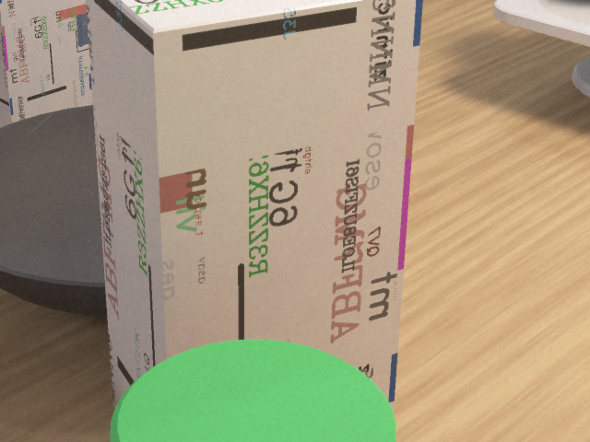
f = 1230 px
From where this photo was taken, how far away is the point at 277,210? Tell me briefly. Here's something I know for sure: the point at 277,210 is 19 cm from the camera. Relative to the camera, the point at 277,210 sits at a depth of 19 cm.
